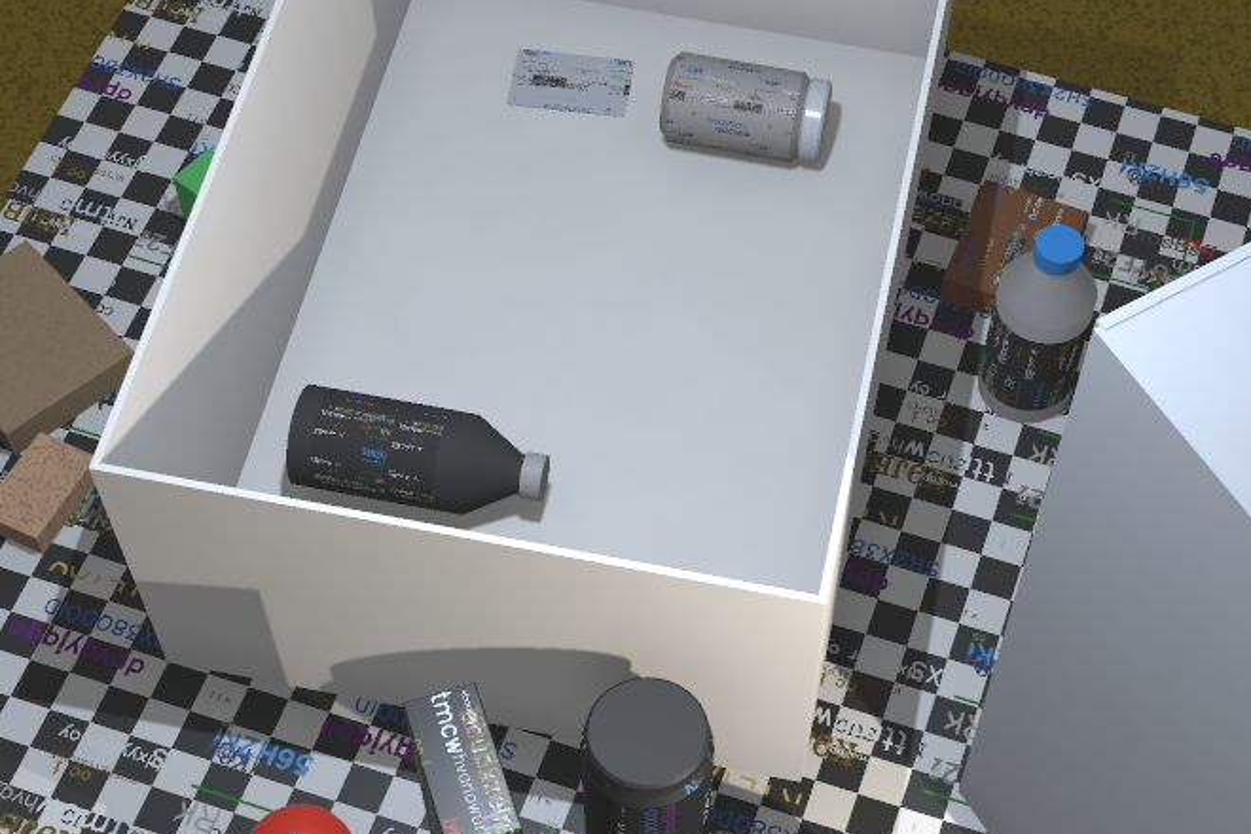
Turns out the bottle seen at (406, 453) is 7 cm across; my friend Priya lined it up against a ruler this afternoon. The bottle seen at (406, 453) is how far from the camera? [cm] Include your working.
True size ~ 7.0 cm (given)
Edge pixels: (409, 505), (427, 406)
Size in pixels = sqrt((427 - 409)**2 + (505 - 406)**2) = 101 px
Focal length ~ 2210 px
Distance from the camera = focal length * true size / size in pixels = 2210 * 7.0 / 101 = 153.2 cm
